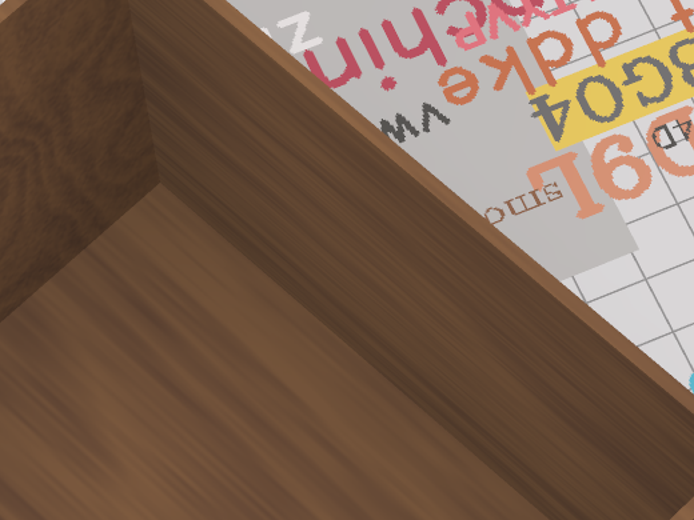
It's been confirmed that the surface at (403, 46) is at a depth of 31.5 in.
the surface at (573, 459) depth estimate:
28.5 in
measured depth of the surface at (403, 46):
31.5 in
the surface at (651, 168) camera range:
31 in
